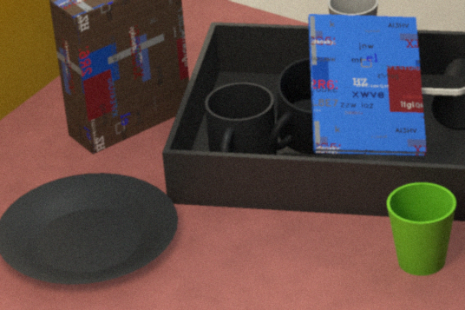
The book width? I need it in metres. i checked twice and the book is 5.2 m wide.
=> 5.2 m can't be right. It looks like about 0.13 m.
